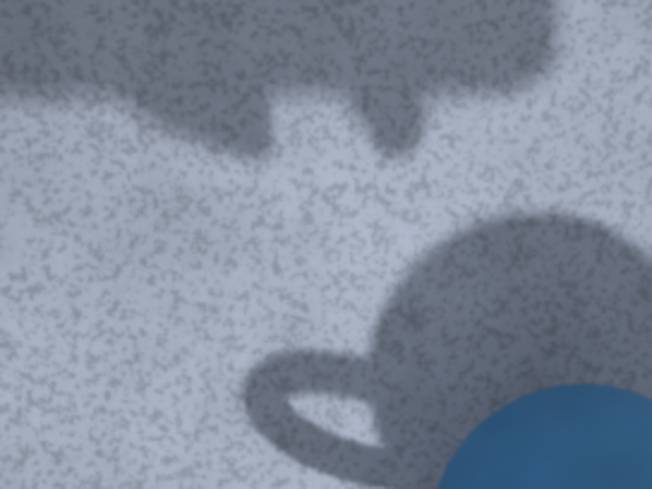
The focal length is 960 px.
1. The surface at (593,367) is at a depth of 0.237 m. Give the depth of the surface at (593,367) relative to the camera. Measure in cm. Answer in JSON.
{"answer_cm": 23.7}
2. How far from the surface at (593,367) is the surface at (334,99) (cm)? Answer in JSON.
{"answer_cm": 9.2}
